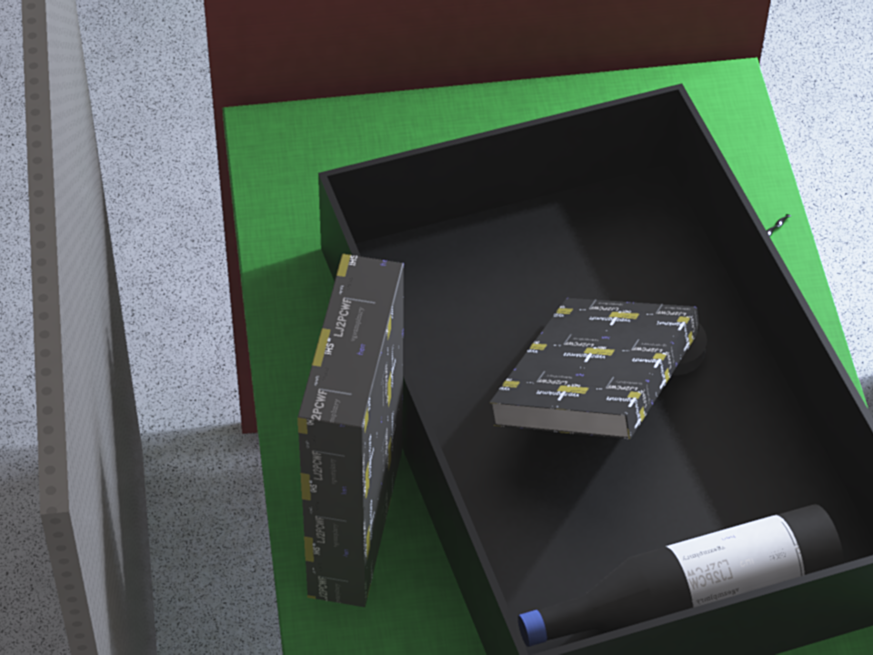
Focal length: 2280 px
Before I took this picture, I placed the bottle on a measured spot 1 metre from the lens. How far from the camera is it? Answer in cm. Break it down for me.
Depth = 100.0 cm (from the question)
No estimate is needed, so the answer is 100.0 cm.
